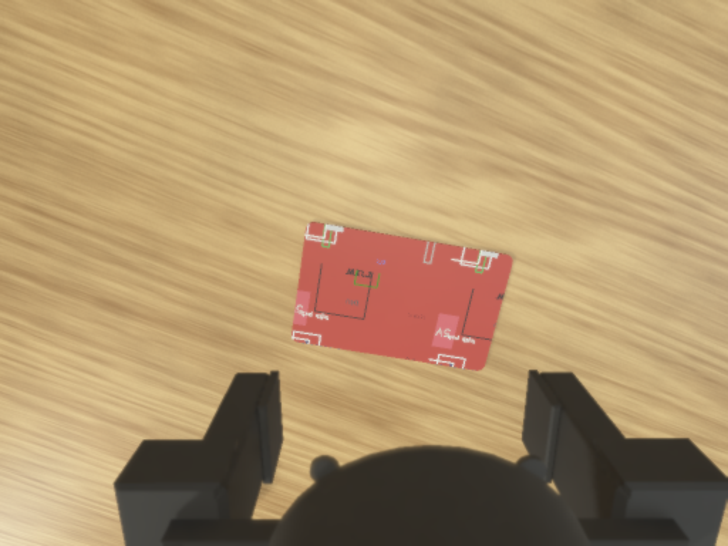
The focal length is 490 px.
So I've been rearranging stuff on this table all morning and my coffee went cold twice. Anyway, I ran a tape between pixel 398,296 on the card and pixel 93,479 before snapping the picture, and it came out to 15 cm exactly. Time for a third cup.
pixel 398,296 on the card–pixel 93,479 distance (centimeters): 15
